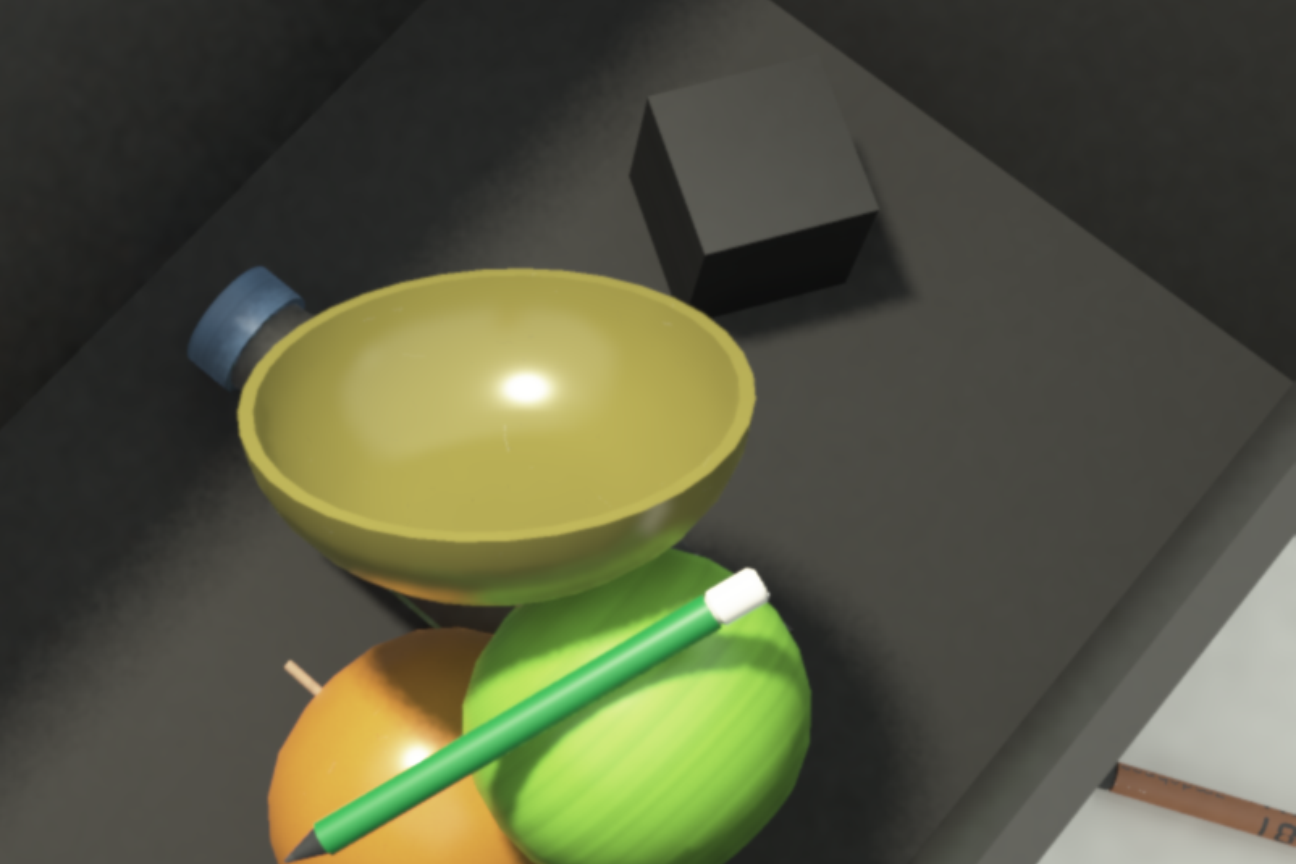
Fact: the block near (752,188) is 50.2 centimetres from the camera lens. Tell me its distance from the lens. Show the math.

Depth = 50.2 cm (given)
No estimate is needed, so the answer is 50.2 cm.
